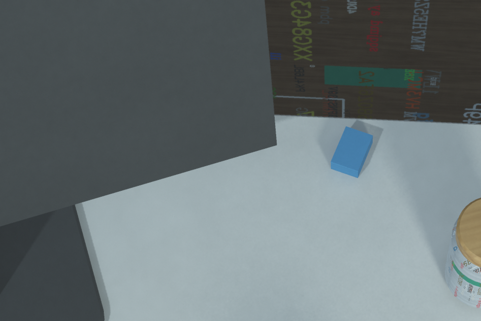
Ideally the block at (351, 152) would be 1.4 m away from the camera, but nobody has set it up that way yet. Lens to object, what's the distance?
Its depth is about 1.139 m.
